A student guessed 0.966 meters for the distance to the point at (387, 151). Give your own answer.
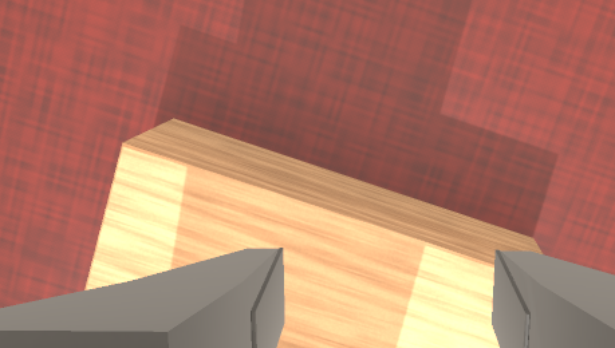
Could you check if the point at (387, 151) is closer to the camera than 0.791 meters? Yes.
